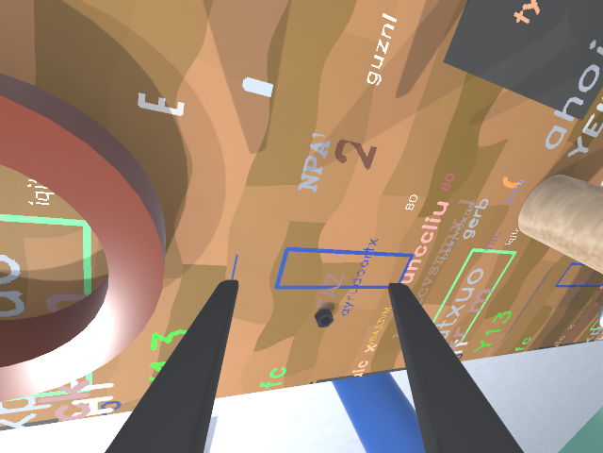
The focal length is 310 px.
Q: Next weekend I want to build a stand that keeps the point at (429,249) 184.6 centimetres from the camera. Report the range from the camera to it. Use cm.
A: 19.1 centimetres.
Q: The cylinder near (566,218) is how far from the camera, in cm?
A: 17.9 centimetres.
